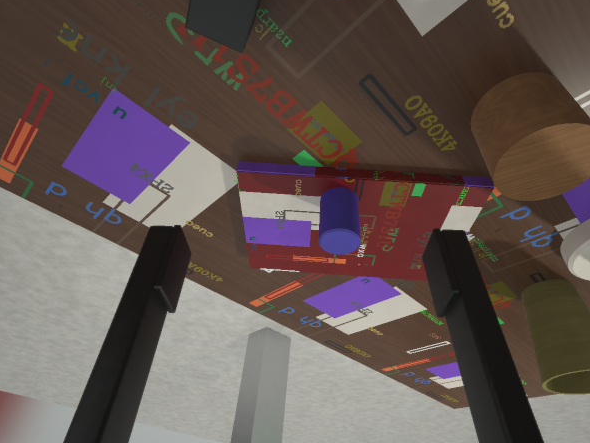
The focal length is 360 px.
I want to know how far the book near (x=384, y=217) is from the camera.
30.3 centimeters.
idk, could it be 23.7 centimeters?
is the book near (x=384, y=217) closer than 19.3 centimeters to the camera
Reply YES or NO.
NO.
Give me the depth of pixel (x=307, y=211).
30.5 centimeters.
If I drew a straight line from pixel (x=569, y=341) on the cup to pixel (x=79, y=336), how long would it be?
253.5 centimeters.
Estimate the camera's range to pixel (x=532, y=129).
18.5 centimeters.
